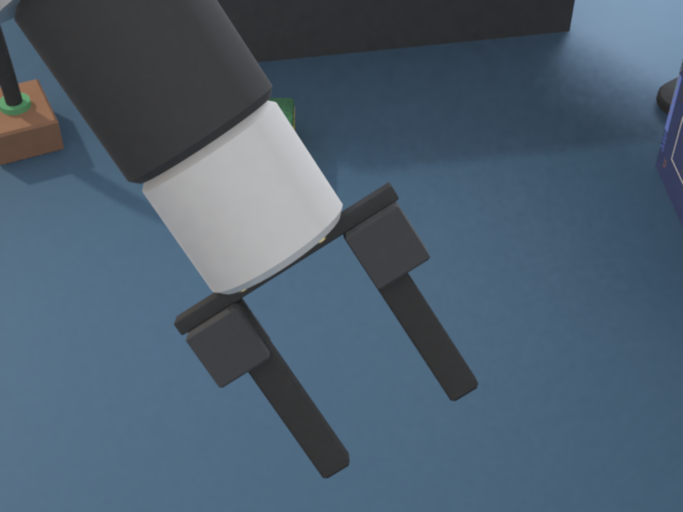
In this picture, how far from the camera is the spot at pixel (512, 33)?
97 centimetres

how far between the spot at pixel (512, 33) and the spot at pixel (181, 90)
66 centimetres

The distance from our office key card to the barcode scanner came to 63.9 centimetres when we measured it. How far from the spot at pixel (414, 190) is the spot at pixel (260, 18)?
22.1 centimetres

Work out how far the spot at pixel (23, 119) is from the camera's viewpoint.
82.8 centimetres

